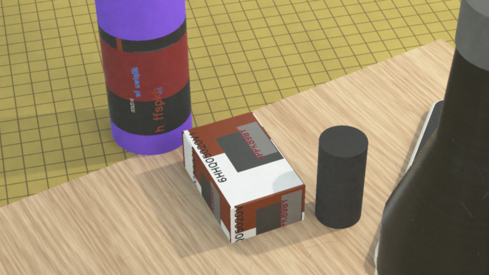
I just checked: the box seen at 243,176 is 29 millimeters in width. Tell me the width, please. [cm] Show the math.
Physical size = 2.9 cm (from the question)
There's nothing to calculate: the width is 2.9 cm.
